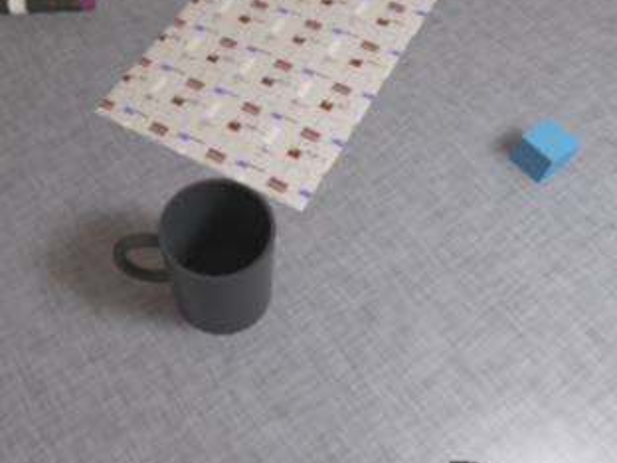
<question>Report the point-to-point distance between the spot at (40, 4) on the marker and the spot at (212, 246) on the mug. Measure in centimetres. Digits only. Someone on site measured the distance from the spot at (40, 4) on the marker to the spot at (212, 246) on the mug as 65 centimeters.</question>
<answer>65</answer>
